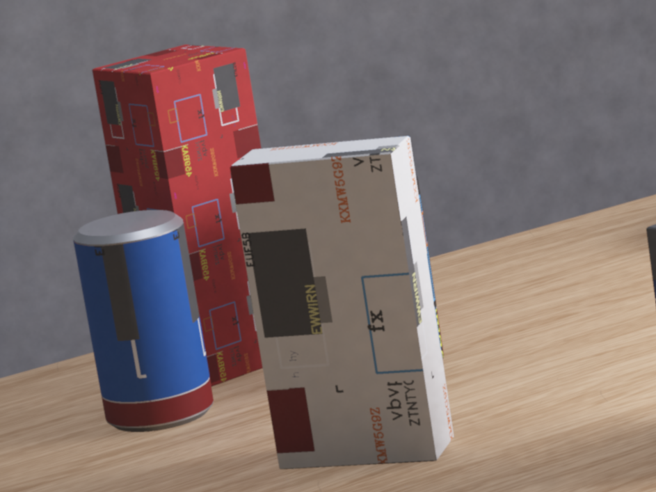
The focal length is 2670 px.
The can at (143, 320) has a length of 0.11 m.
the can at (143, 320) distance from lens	1.31 m
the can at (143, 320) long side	0.11 m
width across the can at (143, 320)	0.05 m
